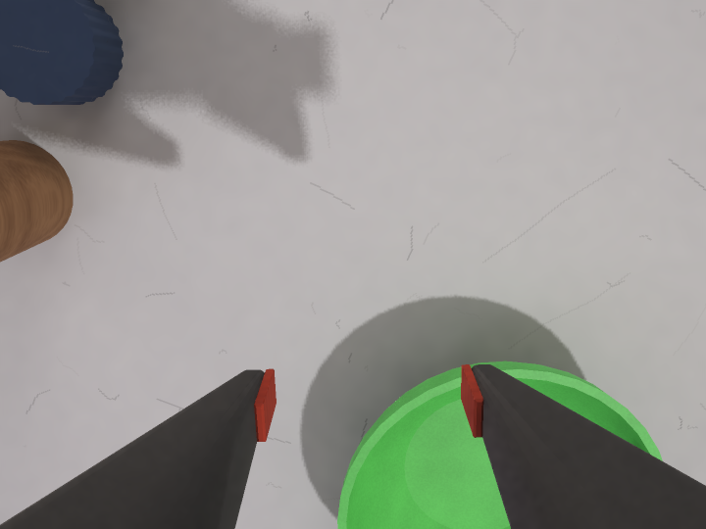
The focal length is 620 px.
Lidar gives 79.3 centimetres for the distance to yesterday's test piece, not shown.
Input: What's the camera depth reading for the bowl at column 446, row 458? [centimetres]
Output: 23.9 cm
